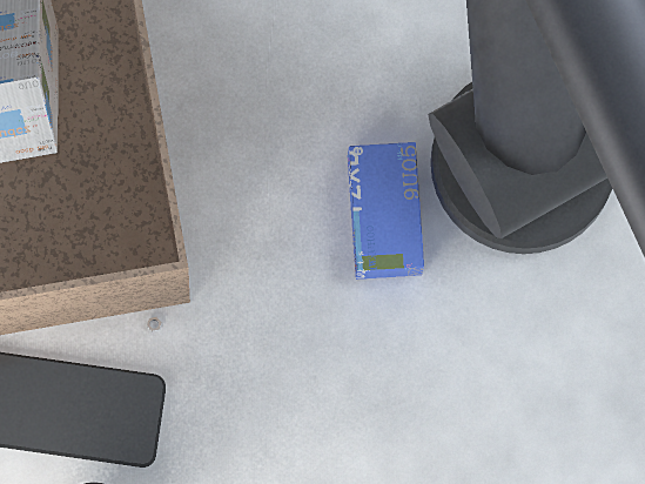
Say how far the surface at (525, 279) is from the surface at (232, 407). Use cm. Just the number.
24
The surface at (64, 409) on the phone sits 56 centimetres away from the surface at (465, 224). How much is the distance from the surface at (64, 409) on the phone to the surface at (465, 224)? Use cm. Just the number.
56
